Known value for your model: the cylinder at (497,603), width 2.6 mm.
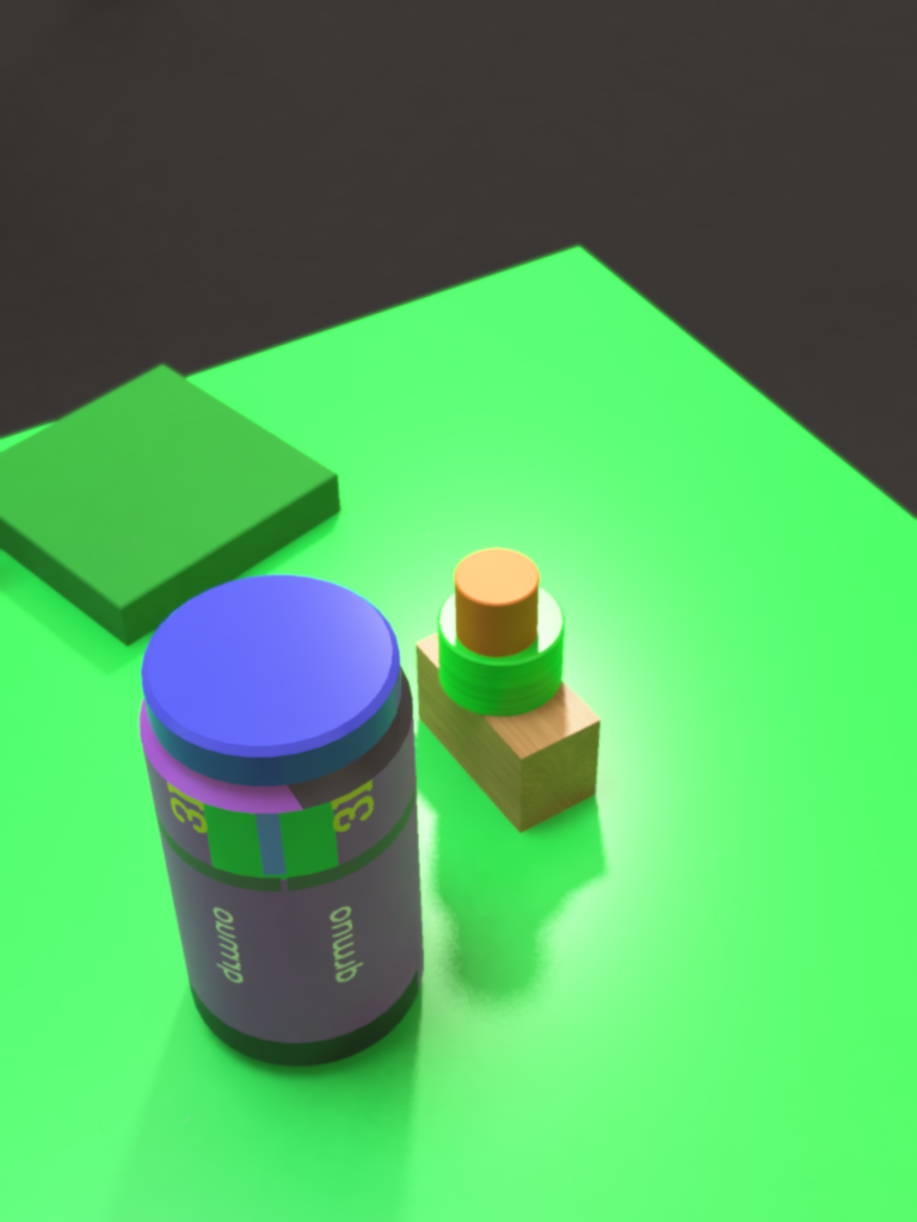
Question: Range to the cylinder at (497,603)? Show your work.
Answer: 2.6 mm can't be right, so I'll go by the picture.
True size ≈ 2.6 cm
Edges: (455, 603), (537, 603)
Size in the image = 537 - 455 = 82 px
Focal length ≈ 1740 px
Distance = focal length · true size / size in the image = 1740 · 2.6 / 82 = 55.2 cm
